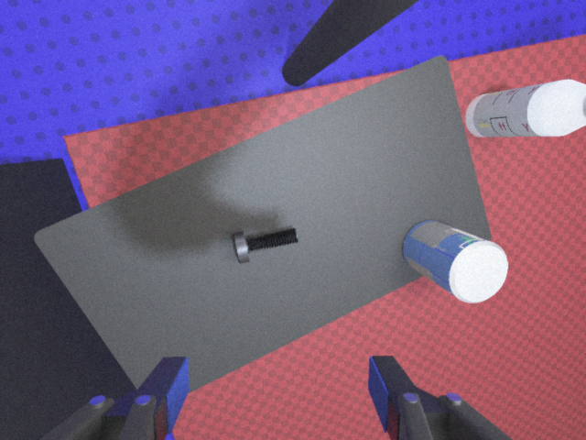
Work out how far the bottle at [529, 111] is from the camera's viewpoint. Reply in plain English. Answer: The camera is separated from the bottle at [529, 111] by 14.1 inches.
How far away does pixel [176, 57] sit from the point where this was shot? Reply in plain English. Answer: The distance from the camera to pixel [176, 57] is 41.2 inches.
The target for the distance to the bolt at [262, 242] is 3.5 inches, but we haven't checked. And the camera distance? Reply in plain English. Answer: The bolt at [262, 242] is at a depth of 16.1 inches.
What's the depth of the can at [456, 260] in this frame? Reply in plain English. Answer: The z-distance from the camera to the can at [456, 260] is 14.6 inches.
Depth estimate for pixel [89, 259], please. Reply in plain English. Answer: The distance between the lens and pixel [89, 259] is 15.7 inches.
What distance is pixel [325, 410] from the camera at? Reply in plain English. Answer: The depth of pixel [325, 410] is 20.2 inches.
